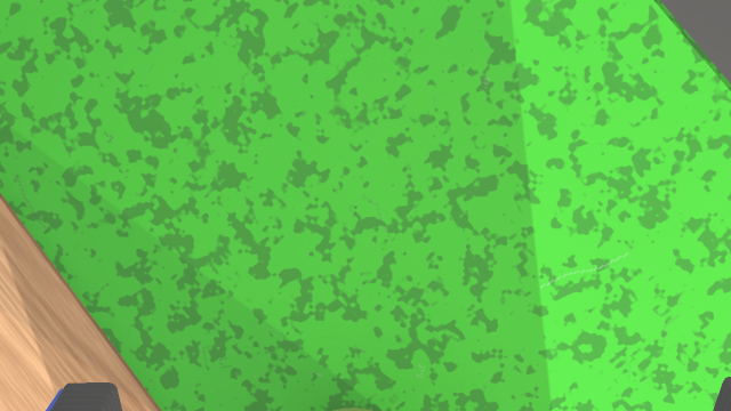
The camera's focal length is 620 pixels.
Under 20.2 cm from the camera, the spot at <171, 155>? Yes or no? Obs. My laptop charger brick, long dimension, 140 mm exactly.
yes
